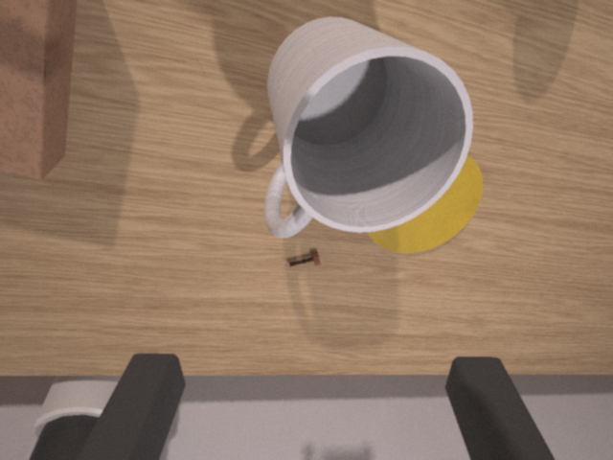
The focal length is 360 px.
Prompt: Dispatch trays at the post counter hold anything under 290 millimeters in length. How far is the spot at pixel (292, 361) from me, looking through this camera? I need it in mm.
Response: 394 millimeters

